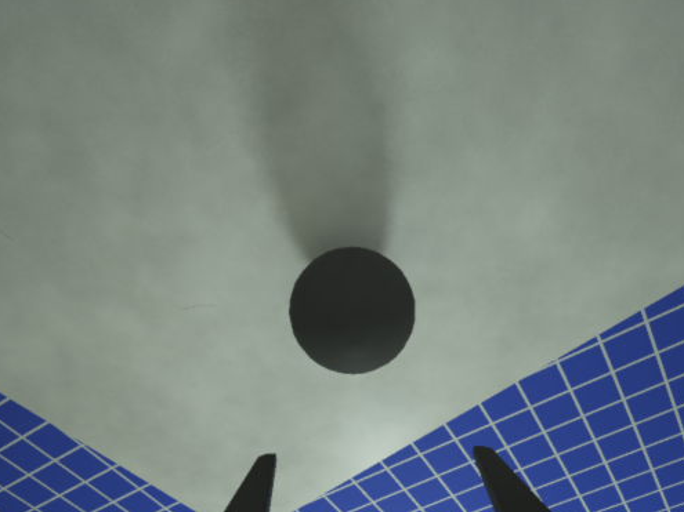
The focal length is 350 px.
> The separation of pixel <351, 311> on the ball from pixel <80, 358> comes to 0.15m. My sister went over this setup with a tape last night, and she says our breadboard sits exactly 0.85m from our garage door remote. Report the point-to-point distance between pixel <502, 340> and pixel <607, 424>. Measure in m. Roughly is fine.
about 0.09m
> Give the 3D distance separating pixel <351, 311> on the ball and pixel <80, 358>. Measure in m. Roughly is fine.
0.15m
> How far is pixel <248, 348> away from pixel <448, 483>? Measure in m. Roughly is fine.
about 0.15m
